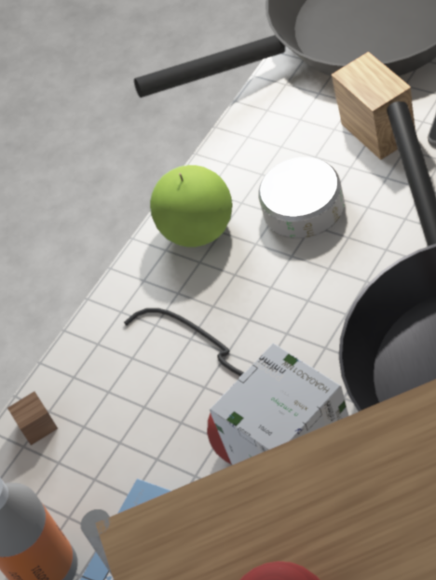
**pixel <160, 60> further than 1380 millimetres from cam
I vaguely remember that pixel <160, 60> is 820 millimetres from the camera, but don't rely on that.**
yes

